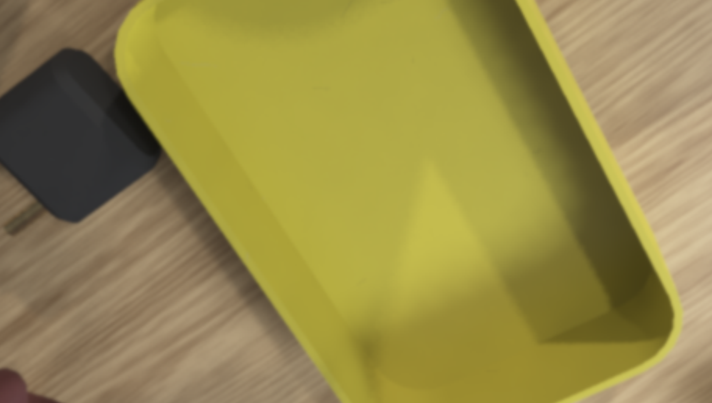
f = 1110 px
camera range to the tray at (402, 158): 29.2 cm
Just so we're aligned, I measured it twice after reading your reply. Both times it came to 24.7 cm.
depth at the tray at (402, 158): 24.7 cm
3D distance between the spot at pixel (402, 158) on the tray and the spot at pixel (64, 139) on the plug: 7 cm
